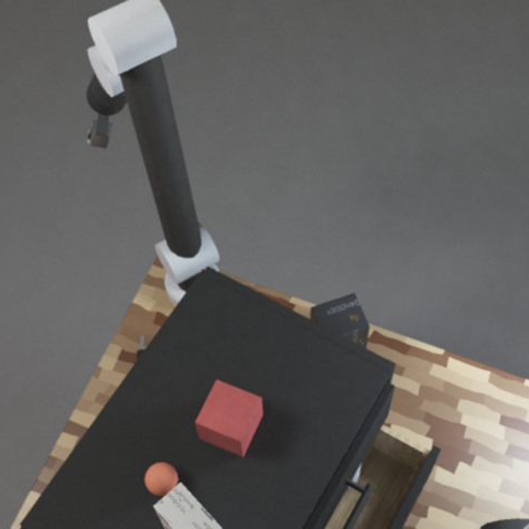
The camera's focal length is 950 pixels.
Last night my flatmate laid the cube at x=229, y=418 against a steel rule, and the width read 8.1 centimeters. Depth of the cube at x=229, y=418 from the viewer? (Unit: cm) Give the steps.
Physical span = 8.1 cm (from the question)
Opposite edges: (203, 406), (255, 428)
Span in the image = sqrt((255 - 203)**2 + (428 - 406)**2) = 56 px
Depth = focal length * physical span / span in the image = 950 * 8.1 / 56 = 137.4 cm
